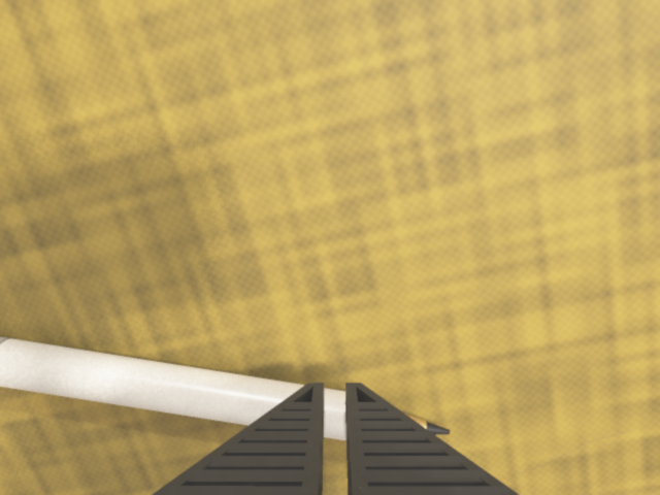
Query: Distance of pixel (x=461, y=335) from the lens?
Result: approx. 12.8 centimeters
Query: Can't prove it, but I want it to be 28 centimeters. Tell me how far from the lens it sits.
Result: approx. 12.8 centimeters
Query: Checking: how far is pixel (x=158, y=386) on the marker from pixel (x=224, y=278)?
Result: approx. 3.3 centimeters
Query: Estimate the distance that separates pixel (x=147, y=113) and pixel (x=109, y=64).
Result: approx. 1.3 centimeters
